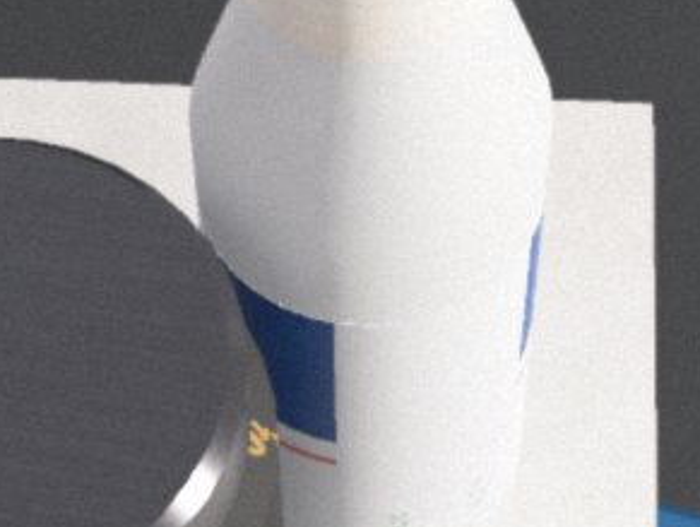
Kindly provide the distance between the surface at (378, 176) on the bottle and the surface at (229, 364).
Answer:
27mm.
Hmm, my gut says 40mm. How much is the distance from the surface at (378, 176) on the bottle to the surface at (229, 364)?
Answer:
27mm.
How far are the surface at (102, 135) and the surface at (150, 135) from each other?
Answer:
8mm.
